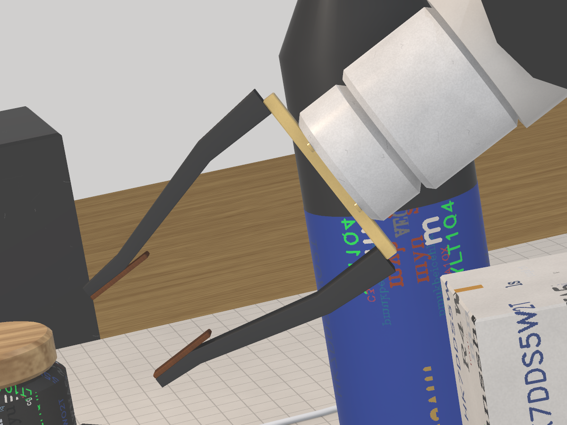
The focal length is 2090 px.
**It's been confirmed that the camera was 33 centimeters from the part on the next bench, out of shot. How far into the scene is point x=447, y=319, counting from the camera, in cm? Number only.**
69.6

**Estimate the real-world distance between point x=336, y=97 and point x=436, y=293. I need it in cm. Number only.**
13.6

